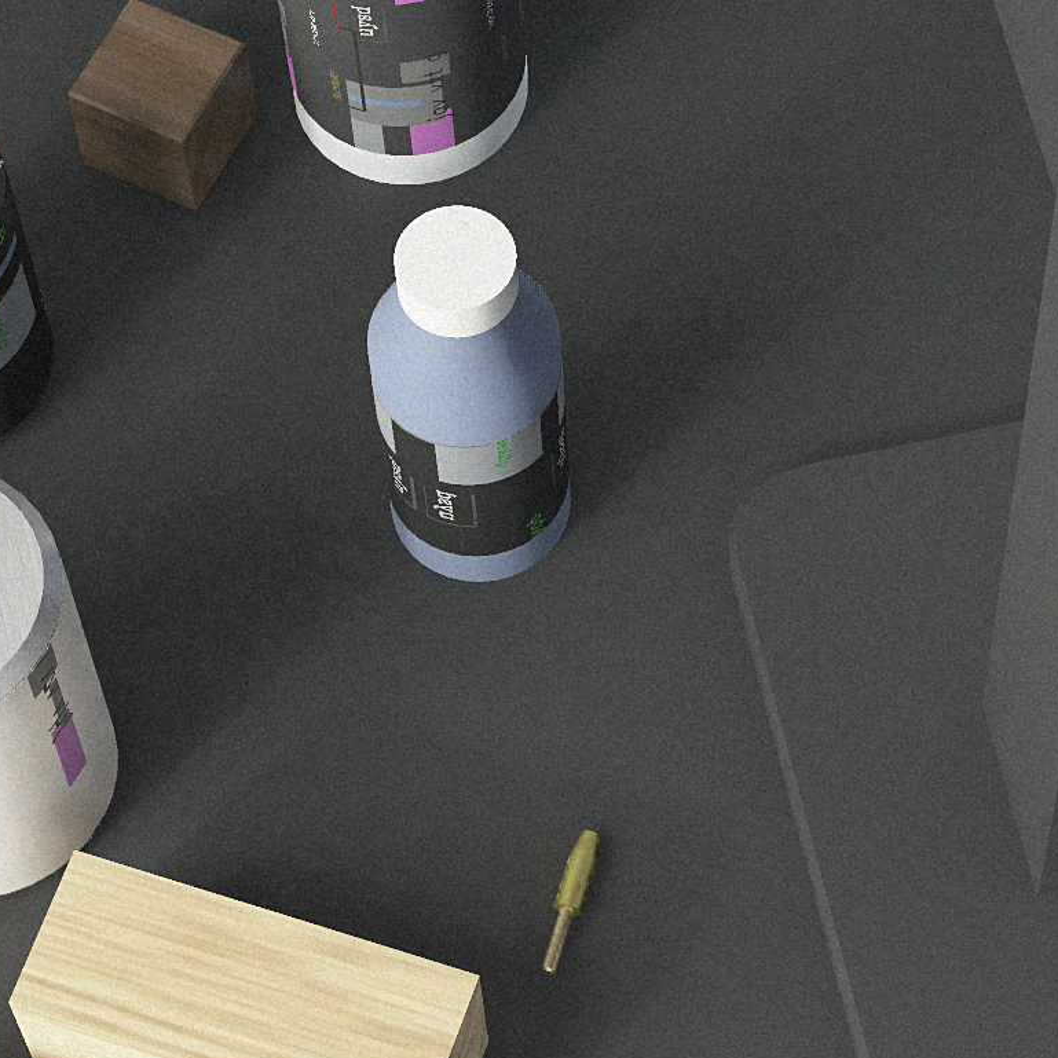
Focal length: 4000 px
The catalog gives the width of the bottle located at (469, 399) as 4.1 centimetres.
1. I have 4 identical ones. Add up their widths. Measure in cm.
That would be 16.4 centimetres.
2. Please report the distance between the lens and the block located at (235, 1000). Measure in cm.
The depth is 84.4 centimetres.
